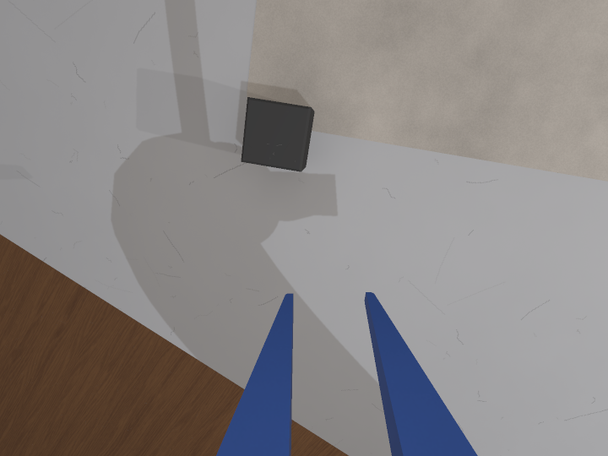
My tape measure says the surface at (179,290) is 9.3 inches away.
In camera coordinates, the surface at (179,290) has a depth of 9.3 inches.
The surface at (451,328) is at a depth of 8.9 inches.
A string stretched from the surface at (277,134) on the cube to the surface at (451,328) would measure 6.7 inches.
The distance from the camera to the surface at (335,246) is 8.5 inches.
